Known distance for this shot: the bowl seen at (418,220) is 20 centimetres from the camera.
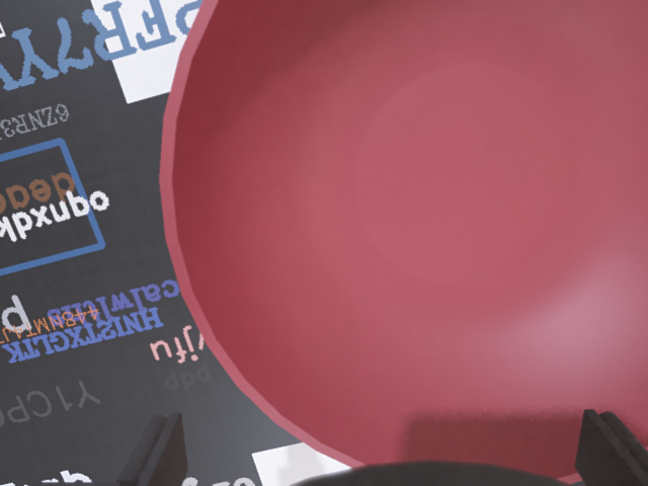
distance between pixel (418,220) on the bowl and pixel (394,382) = 7 centimetres
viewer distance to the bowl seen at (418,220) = 20 centimetres
